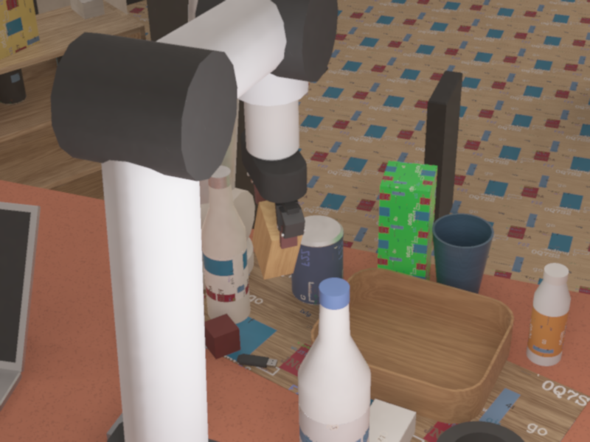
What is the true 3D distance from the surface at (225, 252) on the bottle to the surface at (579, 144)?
Approx. 2.49 meters
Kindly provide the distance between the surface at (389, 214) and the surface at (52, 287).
Approx. 0.51 meters
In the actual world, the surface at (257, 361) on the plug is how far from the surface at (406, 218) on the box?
Approx. 0.28 meters
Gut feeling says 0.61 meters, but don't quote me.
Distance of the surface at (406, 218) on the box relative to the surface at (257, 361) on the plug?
Approx. 0.28 meters
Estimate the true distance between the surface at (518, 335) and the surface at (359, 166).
Approx. 2.11 meters
